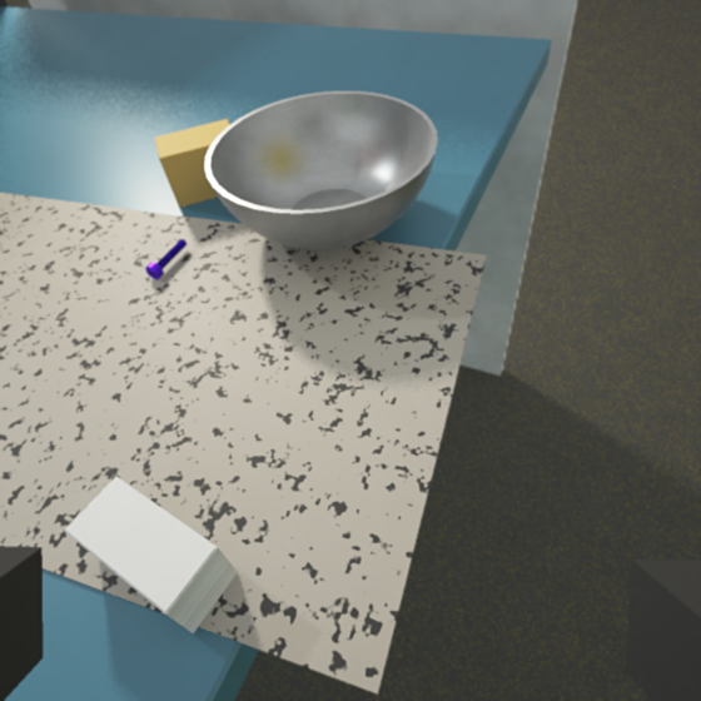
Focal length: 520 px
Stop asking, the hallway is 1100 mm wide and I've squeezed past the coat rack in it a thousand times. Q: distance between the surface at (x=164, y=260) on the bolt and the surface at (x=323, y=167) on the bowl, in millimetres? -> A straight line from the surface at (x=164, y=260) on the bolt to the surface at (x=323, y=167) on the bowl would be 145 mm long.
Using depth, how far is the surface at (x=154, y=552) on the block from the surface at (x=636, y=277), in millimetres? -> A straight line from the surface at (x=154, y=552) on the block to the surface at (x=636, y=277) would be 1322 mm long.
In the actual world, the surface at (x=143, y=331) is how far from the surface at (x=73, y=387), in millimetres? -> The segment joining the surface at (x=143, y=331) and the surface at (x=73, y=387) has a length of 52 mm.
